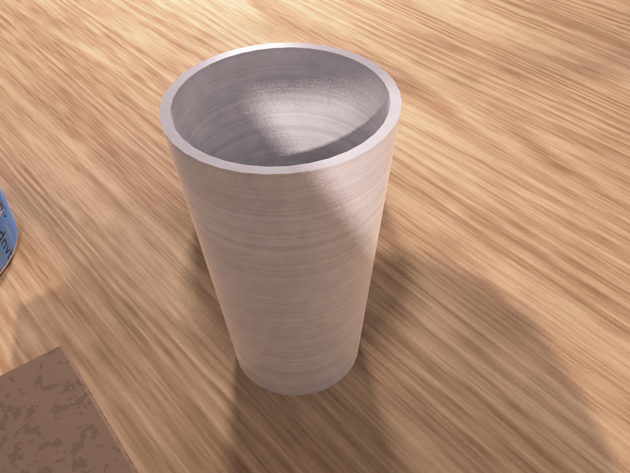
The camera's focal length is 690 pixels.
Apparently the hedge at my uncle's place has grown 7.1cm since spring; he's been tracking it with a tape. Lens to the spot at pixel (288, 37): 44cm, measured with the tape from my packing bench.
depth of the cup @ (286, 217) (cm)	17.6
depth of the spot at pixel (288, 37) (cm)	44
